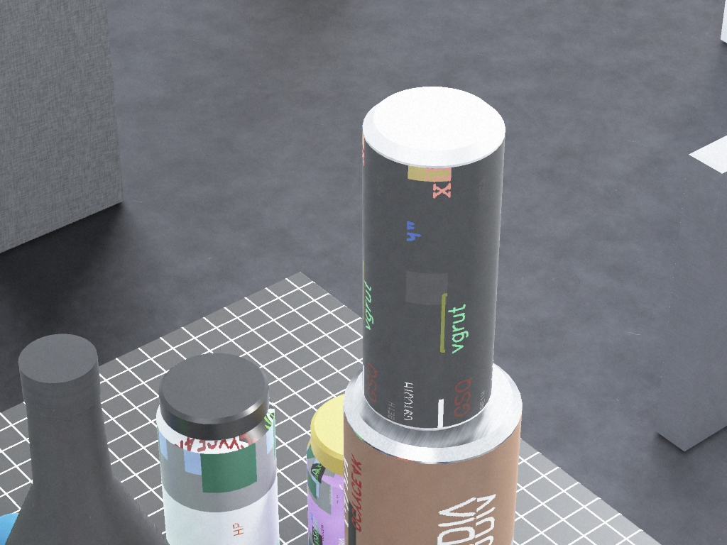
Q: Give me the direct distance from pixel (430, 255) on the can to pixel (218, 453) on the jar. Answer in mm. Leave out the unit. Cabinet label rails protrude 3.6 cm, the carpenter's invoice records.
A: 297
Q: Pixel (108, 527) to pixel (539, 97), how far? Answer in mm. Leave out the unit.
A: 2461
